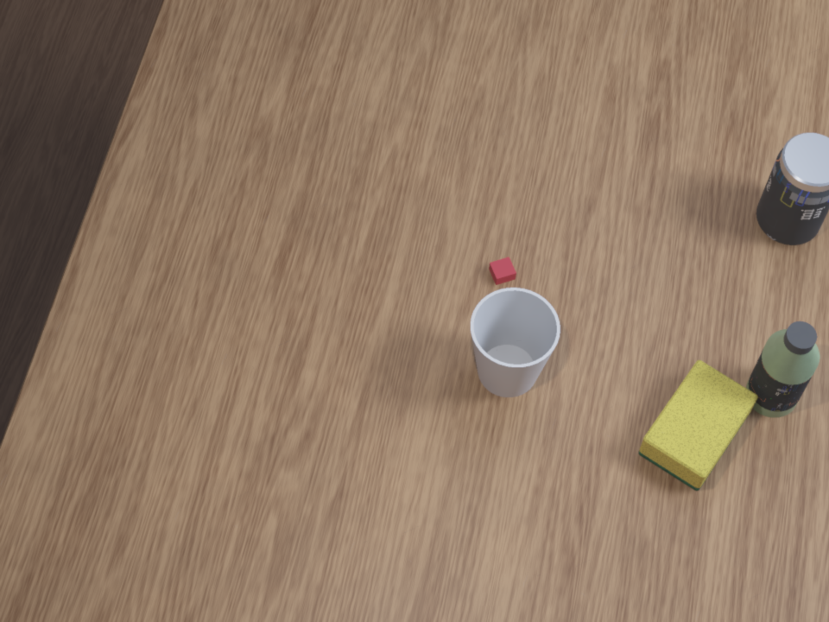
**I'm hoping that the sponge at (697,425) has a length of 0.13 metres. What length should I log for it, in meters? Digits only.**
0.12

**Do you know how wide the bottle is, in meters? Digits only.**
0.05

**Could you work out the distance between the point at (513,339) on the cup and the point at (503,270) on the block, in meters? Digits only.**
0.08

